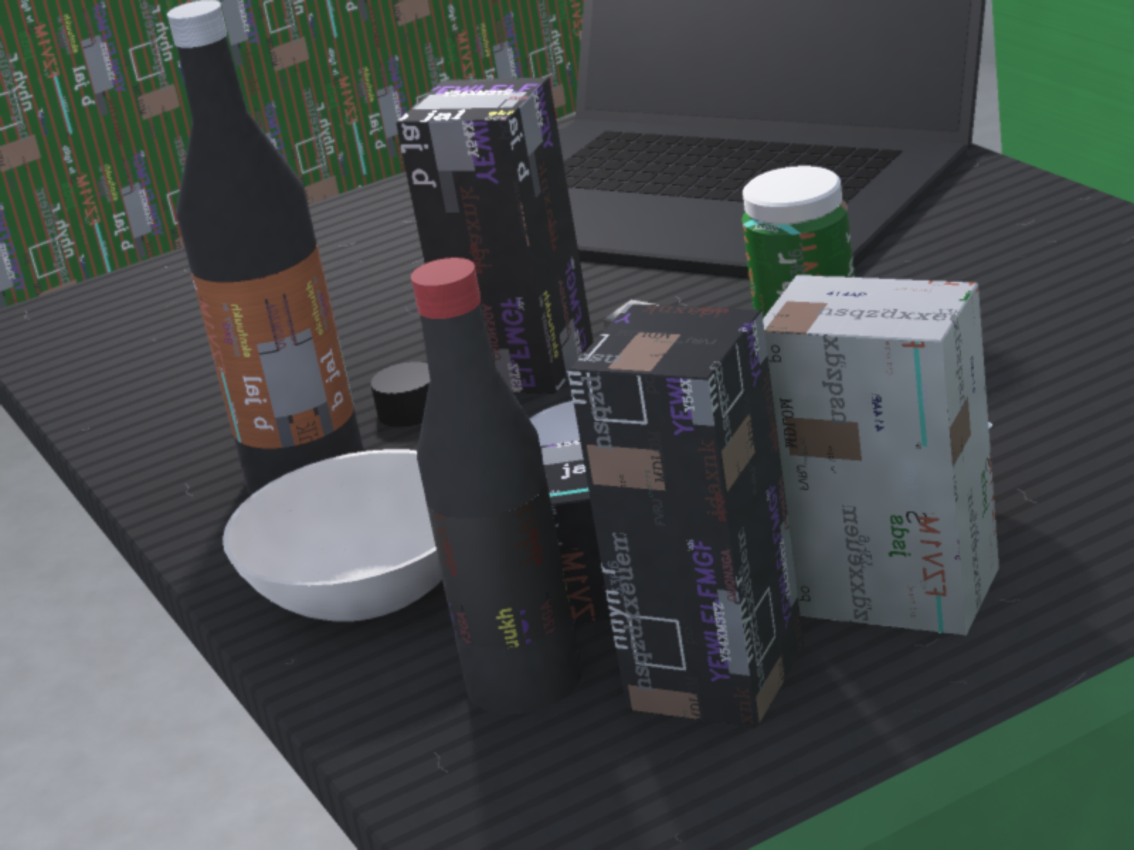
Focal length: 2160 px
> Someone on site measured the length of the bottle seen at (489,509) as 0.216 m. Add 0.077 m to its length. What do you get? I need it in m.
0.293 m
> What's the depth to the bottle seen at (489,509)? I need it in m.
0.94 m
